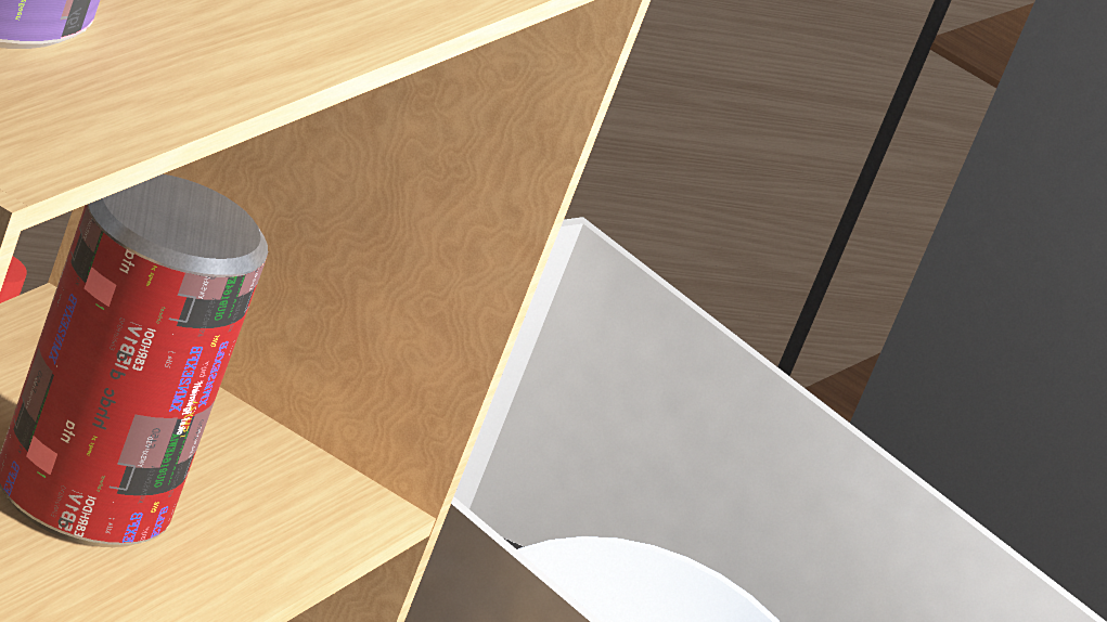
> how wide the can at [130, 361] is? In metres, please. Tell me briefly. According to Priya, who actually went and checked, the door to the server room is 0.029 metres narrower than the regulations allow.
0.07 metres, roughly.
